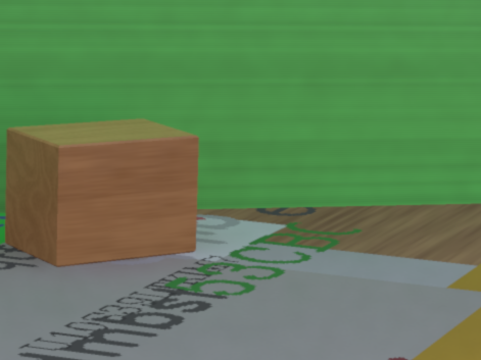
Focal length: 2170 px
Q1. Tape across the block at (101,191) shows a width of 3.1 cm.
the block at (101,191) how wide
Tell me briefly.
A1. 3.1 cm, as you mentioned.

